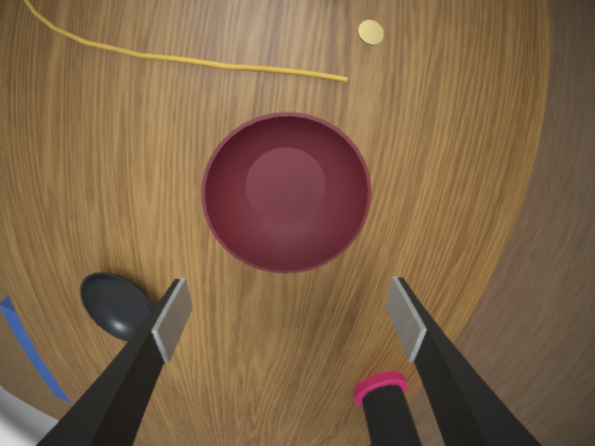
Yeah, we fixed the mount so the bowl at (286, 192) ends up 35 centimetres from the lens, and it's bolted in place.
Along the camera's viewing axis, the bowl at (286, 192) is 35 centimetres out.
